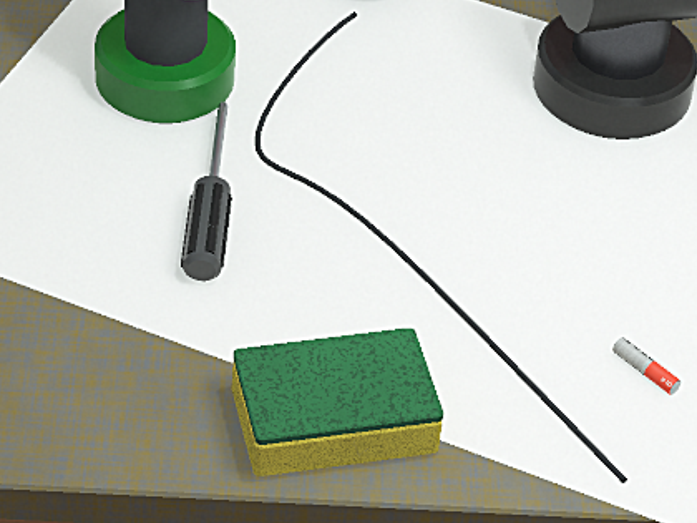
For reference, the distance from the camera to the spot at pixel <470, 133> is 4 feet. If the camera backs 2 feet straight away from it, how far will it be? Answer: 6 feet
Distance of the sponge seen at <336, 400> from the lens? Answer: 3 feet
